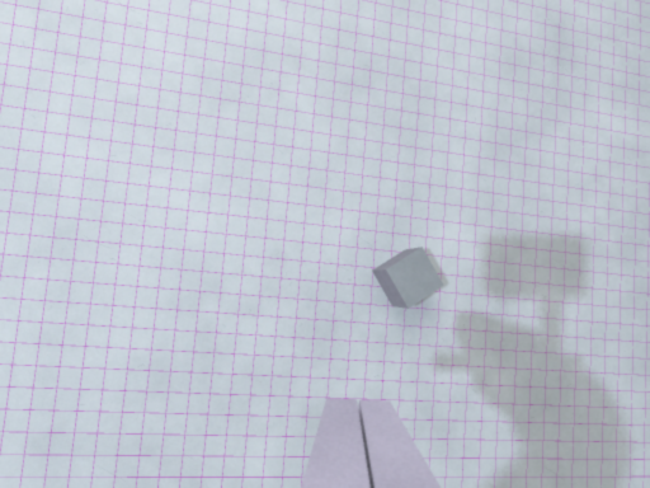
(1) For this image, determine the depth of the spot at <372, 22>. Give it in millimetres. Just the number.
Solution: 424
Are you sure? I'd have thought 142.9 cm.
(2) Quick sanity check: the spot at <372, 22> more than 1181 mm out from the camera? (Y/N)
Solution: N
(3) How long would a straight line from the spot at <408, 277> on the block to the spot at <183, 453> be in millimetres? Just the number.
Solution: 211
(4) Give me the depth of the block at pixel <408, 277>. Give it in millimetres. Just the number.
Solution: 378
